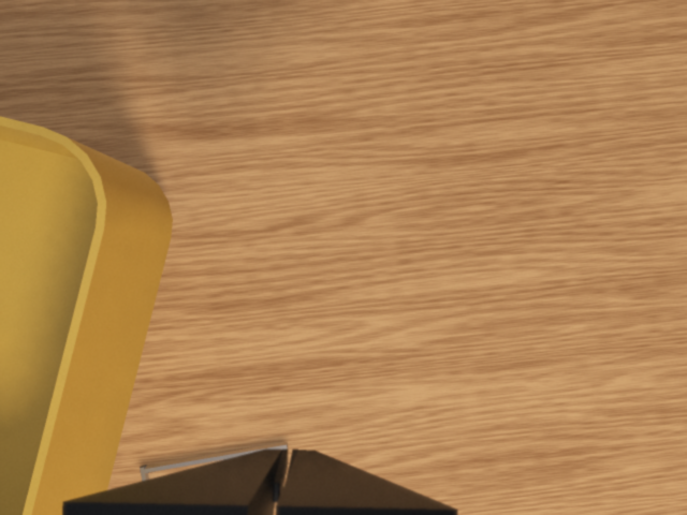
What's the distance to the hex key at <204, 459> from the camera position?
245 millimeters

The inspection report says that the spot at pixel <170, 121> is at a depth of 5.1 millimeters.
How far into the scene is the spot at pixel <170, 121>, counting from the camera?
Roughly 249 millimeters. The 5.1 millimeters figure must have the wrong number or unit.

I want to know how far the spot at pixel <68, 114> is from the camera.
249 millimeters

